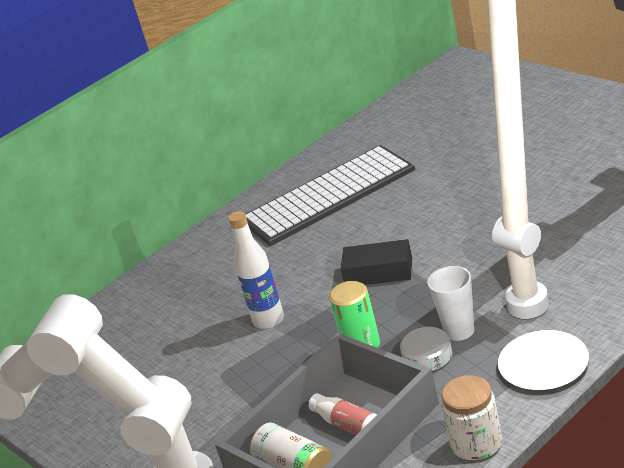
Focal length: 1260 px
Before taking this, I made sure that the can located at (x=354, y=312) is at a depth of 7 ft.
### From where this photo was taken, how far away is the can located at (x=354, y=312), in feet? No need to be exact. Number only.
7

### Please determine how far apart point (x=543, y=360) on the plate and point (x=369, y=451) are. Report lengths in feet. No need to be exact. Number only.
1

